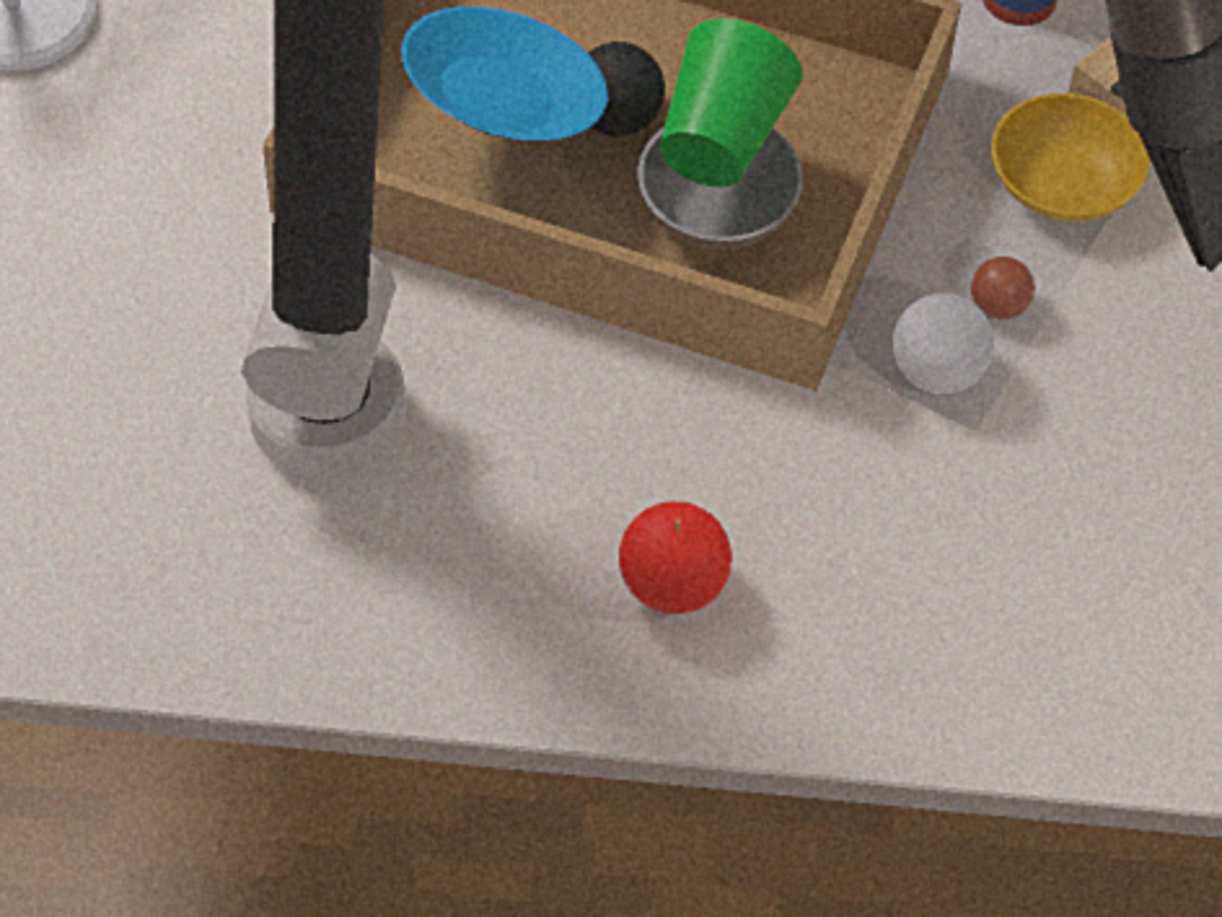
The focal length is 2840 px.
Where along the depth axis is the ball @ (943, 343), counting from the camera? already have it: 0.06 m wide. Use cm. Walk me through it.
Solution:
Real span = 6.0 cm, as given
Edge pixels: (894, 343), (992, 343)
Apparent span = 992 - 894 = 98 px
Depth = focal length · real span / apparent span = 2840 · 6.0 / 98 = 173.9 cm
